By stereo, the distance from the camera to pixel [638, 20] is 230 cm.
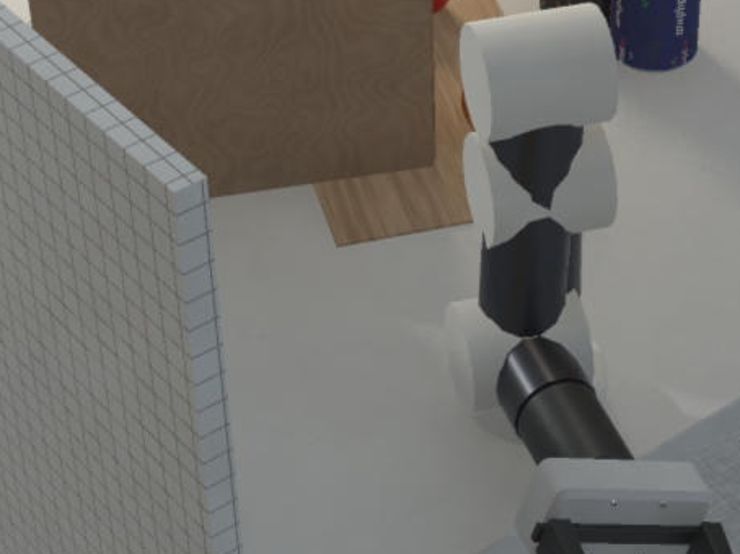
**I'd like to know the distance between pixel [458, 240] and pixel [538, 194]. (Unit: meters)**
0.37 m

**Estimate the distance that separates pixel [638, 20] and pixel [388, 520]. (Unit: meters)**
0.67 m

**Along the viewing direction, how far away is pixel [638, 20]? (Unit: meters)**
2.3 m

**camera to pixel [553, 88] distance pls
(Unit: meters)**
1.73 m

